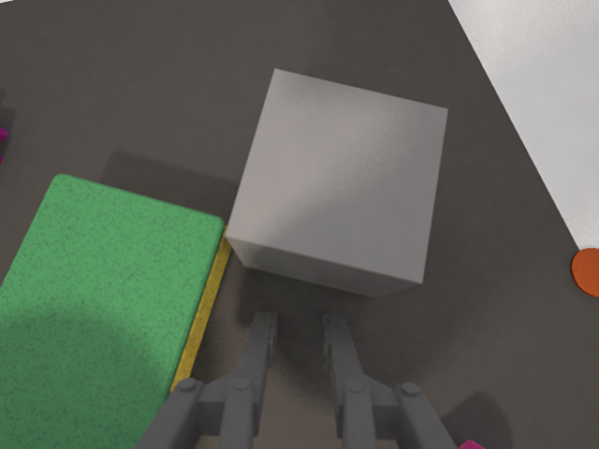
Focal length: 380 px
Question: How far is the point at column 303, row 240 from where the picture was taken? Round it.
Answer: 11cm

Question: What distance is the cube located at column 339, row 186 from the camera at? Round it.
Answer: 11cm

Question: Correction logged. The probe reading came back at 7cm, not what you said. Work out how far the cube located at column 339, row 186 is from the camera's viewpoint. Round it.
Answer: 7cm

